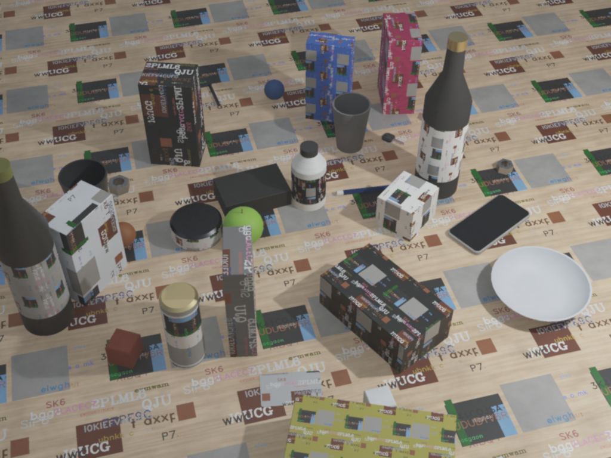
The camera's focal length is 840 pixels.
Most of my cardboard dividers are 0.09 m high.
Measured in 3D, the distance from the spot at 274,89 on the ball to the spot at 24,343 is 0.68 m.
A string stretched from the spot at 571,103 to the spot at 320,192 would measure 0.58 m.
